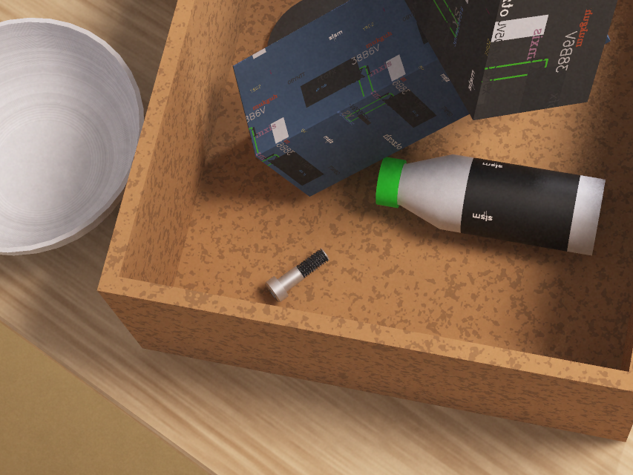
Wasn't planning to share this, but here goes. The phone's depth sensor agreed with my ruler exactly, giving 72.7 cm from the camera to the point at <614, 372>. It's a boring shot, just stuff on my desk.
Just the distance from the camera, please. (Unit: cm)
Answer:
72.7 cm
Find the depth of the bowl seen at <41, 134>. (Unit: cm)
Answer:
91.6 cm
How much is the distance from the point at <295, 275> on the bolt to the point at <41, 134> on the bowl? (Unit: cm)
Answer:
18.1 cm
